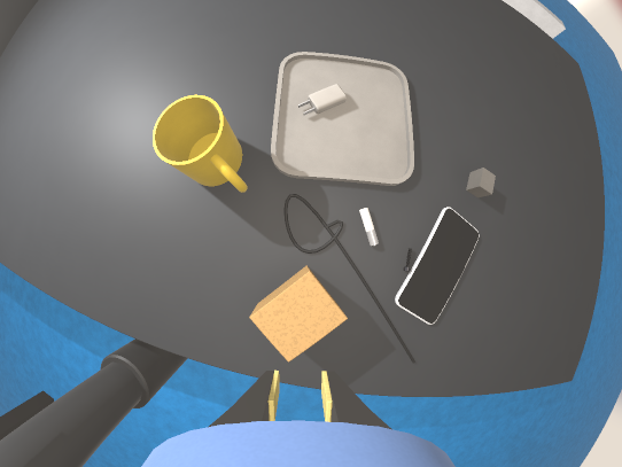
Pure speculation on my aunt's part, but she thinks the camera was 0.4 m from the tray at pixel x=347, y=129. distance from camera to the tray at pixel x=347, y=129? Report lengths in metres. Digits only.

0.304

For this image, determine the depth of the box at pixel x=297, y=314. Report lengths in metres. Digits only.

0.234

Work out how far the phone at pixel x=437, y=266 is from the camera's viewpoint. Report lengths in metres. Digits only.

0.3

